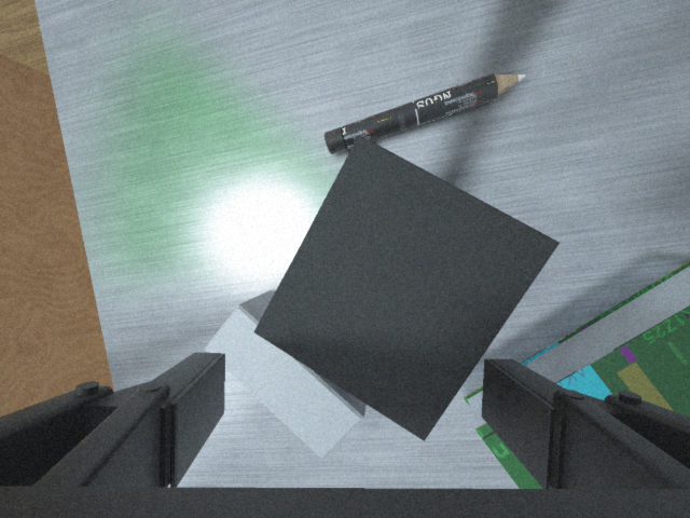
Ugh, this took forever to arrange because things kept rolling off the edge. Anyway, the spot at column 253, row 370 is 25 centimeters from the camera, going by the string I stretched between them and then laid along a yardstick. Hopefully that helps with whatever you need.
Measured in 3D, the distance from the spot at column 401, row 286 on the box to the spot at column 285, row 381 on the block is 13.7 centimeters.
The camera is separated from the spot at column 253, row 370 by 25 centimeters.
